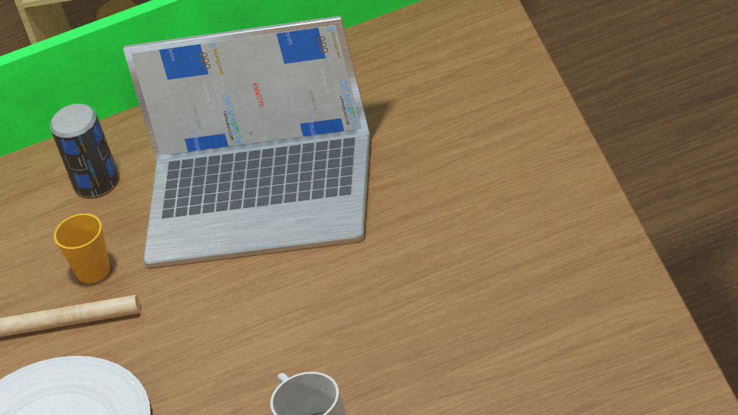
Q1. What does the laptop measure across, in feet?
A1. ~1 ft

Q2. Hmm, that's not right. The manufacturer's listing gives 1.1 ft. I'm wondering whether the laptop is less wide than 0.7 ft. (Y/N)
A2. N

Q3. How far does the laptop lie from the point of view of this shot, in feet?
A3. ~16.7 ft

